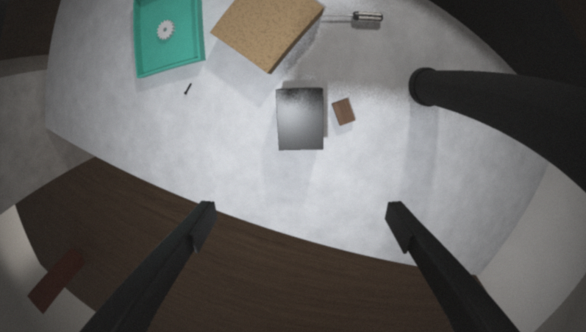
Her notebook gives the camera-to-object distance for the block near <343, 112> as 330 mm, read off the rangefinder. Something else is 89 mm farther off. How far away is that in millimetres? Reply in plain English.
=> Going by the figure you gave, it's 419 mm.
